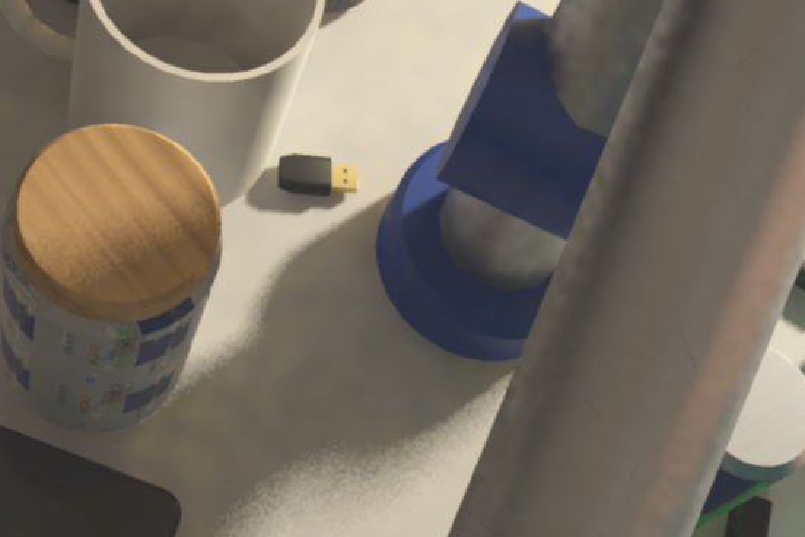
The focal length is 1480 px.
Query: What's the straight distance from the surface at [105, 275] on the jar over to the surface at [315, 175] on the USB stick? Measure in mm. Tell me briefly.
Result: 186mm or so.
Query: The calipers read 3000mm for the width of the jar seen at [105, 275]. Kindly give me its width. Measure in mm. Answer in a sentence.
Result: That 3000mm doesn't fit this picture. I'd estimate 70mm.
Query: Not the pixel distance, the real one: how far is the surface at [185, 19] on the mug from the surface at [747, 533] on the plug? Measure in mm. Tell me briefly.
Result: Straight line: 331mm.
